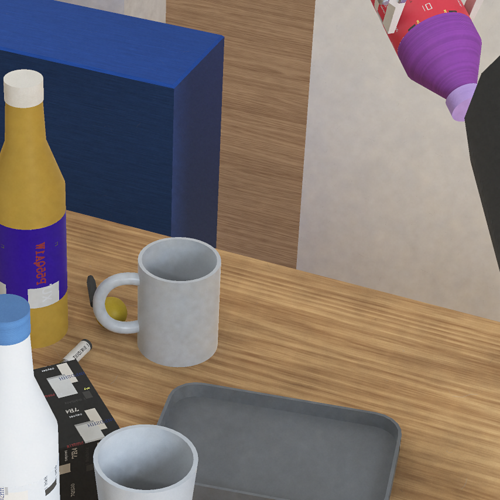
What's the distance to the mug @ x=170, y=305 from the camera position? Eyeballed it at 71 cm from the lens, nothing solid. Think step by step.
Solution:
Real size: about 10.0 cm
Opposite edges: (93, 298), (219, 303)
Apparent size = sqrt((219 - 93)^2 + (303 - 298)^2) = 126 px
Focal length: about 1650 px
Depth = focal length * real size / apparent size = 1650 * 10.0 / 126 = 131.0 cm
